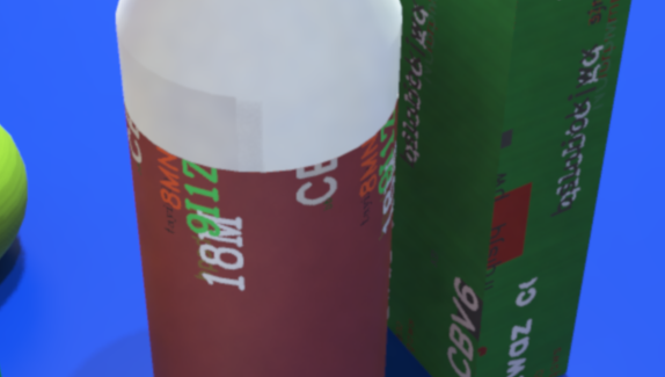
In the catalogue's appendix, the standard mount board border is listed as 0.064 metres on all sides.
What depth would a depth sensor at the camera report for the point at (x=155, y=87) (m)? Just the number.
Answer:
0.317
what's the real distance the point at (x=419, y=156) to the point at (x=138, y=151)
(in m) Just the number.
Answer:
0.098
